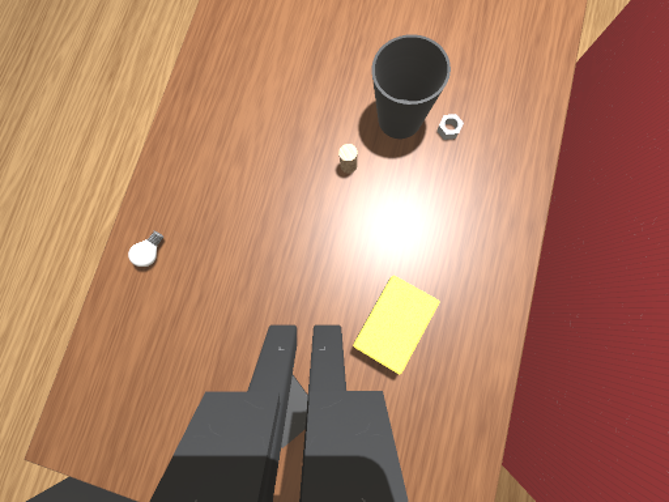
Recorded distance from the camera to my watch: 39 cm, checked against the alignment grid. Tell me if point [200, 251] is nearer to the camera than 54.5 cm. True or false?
True

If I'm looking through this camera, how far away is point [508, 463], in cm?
85.6 cm

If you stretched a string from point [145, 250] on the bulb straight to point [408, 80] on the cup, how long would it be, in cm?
37.1 cm

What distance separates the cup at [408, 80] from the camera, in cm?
41.1 cm

